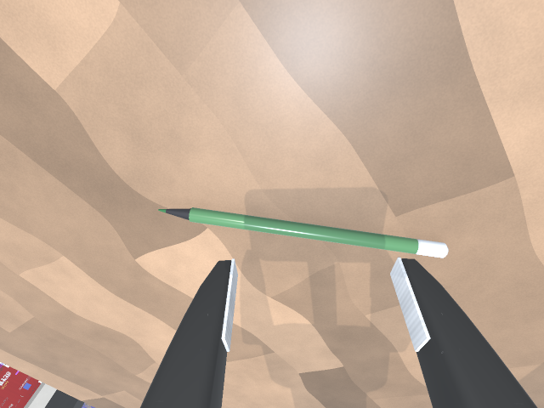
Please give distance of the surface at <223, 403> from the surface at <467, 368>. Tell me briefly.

282 mm

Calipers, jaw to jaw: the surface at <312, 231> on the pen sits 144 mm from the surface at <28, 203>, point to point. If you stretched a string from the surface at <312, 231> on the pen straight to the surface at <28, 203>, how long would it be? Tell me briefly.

Straight line: 144 mm.

